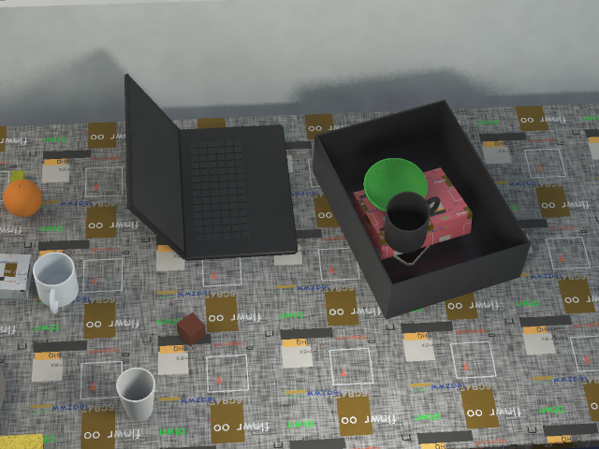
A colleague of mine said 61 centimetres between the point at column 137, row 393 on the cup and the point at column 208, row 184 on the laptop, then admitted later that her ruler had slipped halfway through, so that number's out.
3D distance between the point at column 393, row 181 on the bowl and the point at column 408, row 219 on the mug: 11 centimetres
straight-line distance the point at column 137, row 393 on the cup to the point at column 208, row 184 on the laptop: 52 centimetres
